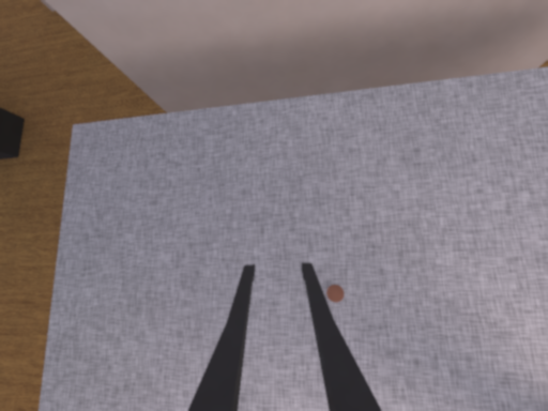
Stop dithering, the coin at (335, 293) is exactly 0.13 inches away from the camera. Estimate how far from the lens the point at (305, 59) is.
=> 25 inches.
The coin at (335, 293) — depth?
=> That 0.13 inches doesn't fit this picture. I'd estimate 14 inches.
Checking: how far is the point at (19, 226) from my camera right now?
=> 56 inches.
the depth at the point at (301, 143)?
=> 16 inches.
